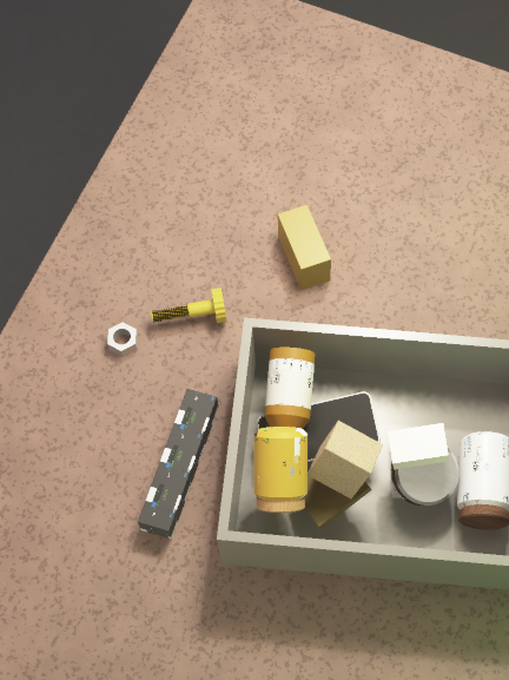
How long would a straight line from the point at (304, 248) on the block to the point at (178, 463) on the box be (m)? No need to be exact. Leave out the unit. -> 0.4
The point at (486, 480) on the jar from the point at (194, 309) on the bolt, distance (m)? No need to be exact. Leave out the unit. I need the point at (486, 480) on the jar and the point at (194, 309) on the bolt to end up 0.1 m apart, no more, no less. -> 0.5
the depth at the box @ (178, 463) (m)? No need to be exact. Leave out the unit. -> 1.6
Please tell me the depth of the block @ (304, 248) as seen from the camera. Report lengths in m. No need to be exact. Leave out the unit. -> 1.7
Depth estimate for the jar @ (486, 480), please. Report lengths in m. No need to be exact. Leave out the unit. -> 1.5
